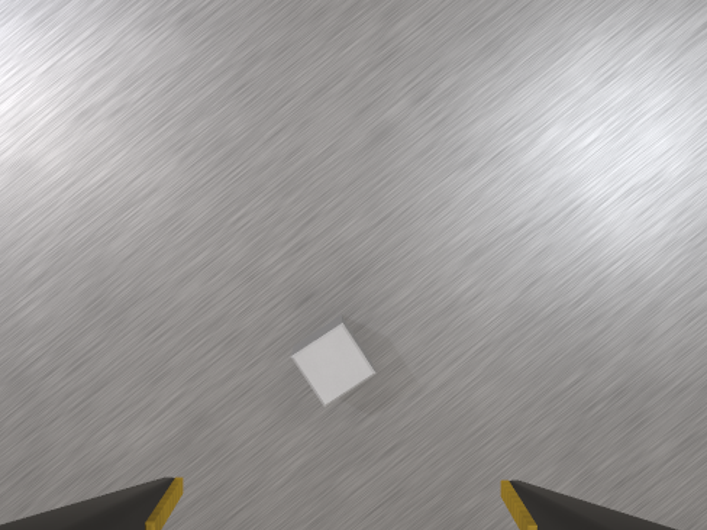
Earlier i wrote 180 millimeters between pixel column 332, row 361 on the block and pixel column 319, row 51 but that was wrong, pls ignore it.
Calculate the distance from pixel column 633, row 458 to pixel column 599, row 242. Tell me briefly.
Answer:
Roughly 123 millimeters in a straight line.
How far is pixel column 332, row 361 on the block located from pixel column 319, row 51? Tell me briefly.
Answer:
Approximately 163 millimeters.
